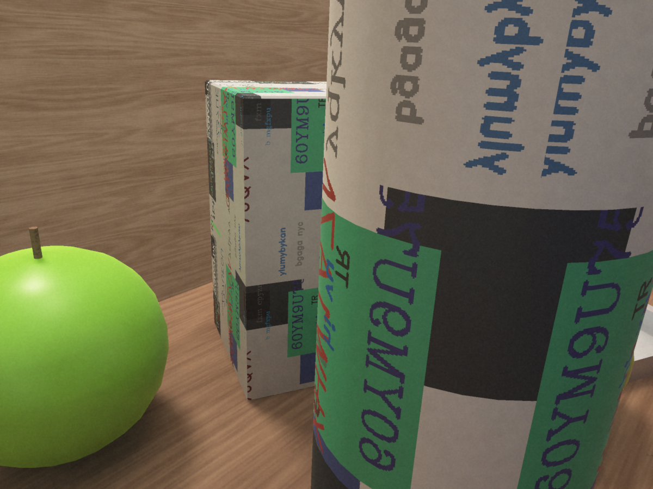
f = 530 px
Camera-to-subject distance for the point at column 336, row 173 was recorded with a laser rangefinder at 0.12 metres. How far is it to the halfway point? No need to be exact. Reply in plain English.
That would be 0.06 metres.
